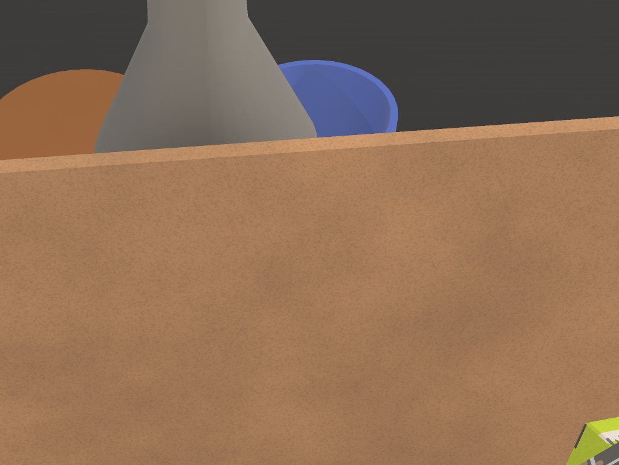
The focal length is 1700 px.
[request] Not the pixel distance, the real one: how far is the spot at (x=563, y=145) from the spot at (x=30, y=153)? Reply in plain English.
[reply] Close to 24.9 cm.
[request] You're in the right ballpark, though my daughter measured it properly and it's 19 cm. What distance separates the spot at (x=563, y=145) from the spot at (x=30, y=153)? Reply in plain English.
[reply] It's 19 cm, as stated.
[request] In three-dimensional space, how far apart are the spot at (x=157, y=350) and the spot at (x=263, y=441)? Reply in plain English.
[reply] I get 4.8 cm.
